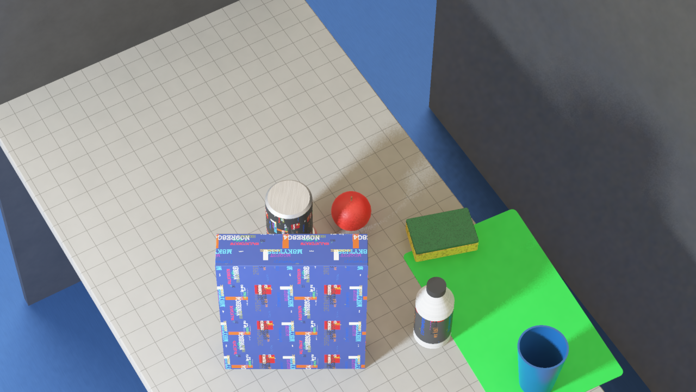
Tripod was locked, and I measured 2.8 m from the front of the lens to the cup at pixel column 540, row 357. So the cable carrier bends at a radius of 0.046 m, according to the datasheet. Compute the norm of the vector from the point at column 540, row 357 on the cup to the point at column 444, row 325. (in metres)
0.16 m.
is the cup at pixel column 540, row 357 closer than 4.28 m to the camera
Yes.
